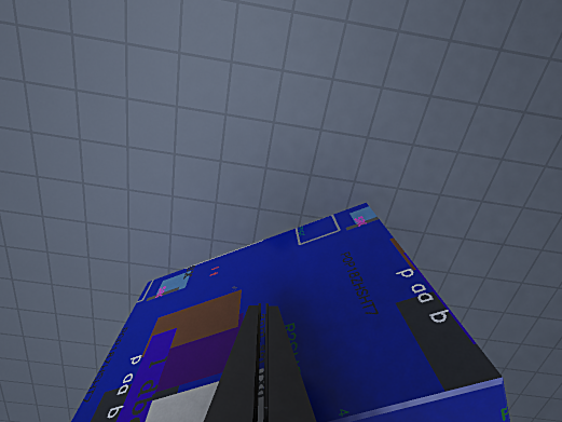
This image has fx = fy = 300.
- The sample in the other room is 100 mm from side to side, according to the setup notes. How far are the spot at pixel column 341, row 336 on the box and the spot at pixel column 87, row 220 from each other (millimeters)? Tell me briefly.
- It's about 144 millimetres.
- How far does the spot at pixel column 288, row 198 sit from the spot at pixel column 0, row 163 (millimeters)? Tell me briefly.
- About 149 millimetres, straight-line.
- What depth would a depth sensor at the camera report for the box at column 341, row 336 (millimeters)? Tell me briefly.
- I'd estimate 98 millimetres.
